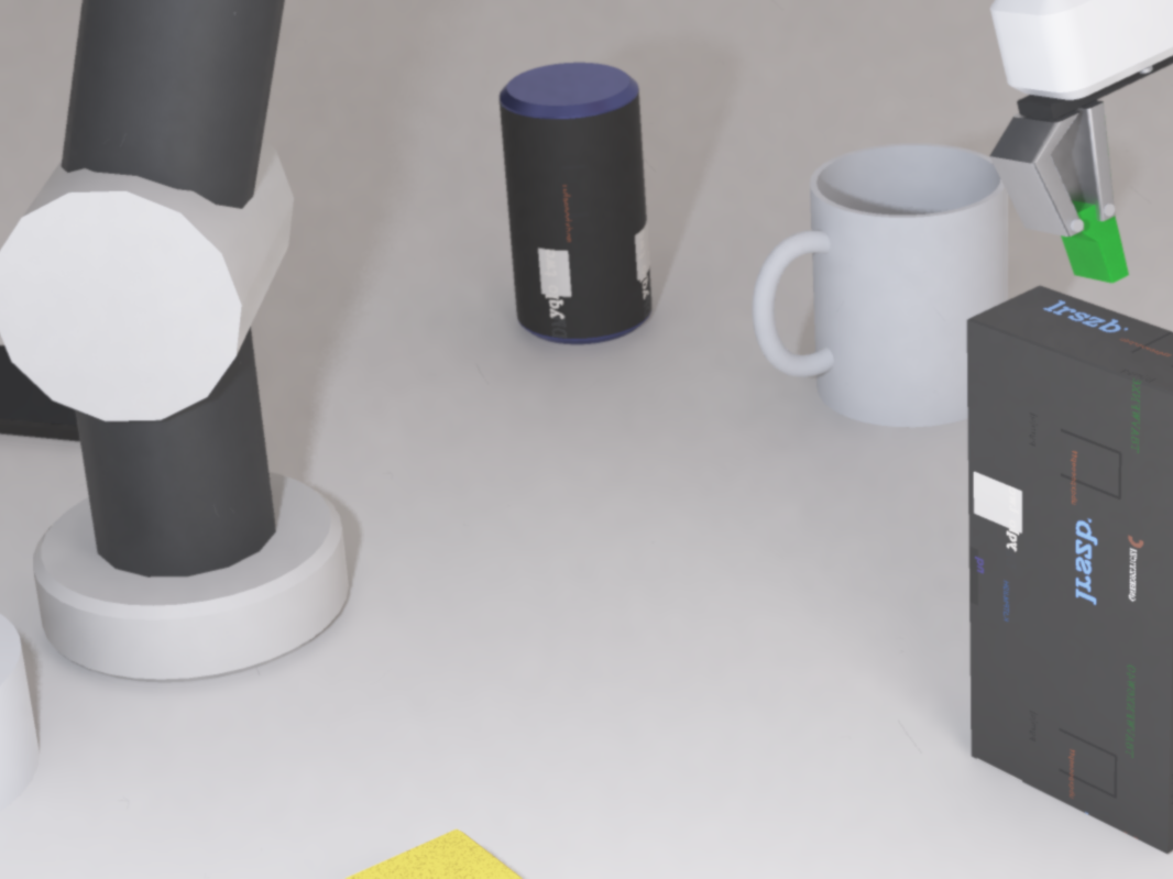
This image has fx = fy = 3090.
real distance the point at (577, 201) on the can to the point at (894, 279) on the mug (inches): 7
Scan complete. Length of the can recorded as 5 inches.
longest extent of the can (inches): 5
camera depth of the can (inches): 54
